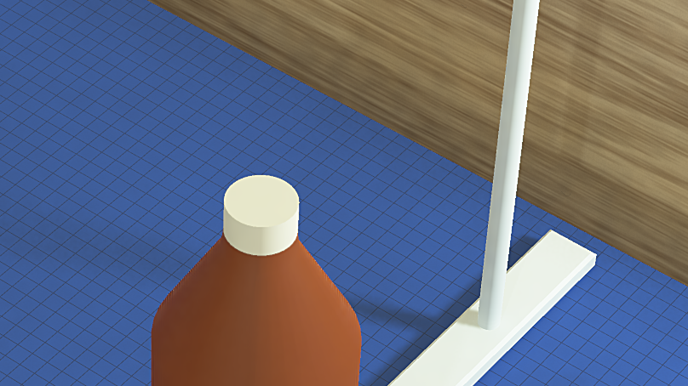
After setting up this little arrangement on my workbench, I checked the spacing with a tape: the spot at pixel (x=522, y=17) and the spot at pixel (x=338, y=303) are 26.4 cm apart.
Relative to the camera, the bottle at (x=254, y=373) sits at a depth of 133.8 cm.
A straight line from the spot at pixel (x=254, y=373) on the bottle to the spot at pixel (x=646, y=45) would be 57.6 cm long.
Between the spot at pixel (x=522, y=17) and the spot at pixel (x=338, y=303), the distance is 26.4 cm.
